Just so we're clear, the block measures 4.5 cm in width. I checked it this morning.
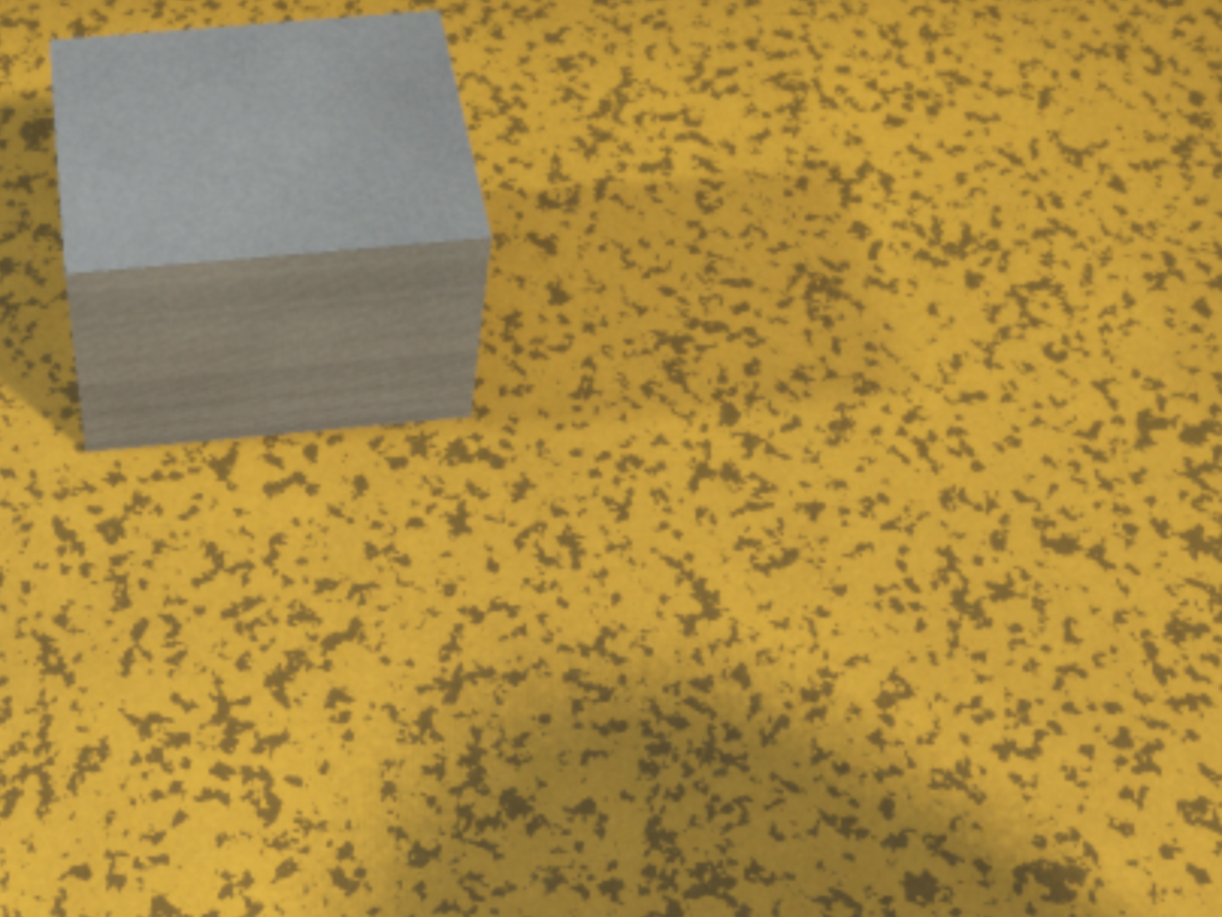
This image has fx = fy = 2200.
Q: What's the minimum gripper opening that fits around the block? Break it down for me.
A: Actual span = 4.5 cm, as given
So the width is 4.5 cm.
